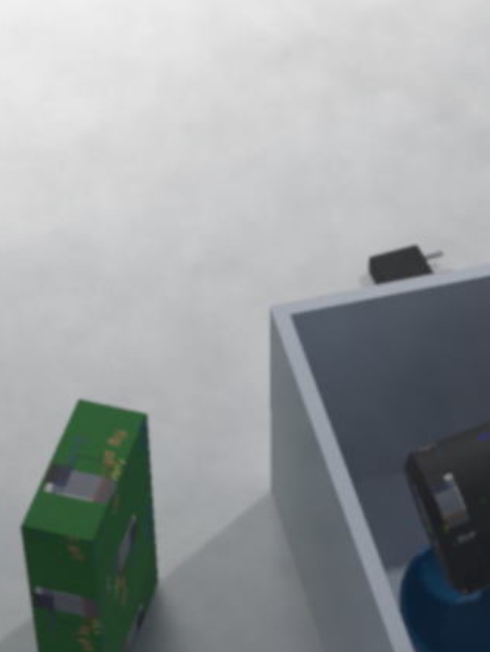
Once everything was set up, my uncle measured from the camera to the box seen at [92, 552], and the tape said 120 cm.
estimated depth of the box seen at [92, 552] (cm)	120
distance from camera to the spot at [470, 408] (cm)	139.6
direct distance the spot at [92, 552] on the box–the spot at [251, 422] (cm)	27.9
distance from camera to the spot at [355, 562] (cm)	118.7
